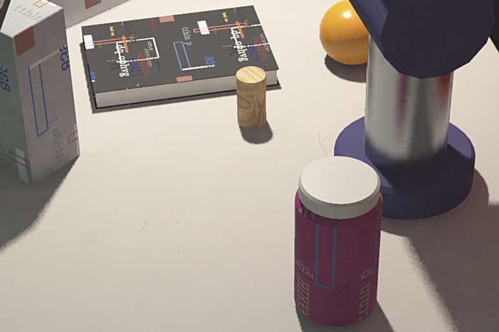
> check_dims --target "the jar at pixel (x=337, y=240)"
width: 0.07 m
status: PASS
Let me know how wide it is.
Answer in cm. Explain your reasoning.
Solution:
Real size = 7.0 cm (your figure)
No estimate is needed, so the answer is 7.0 cm.
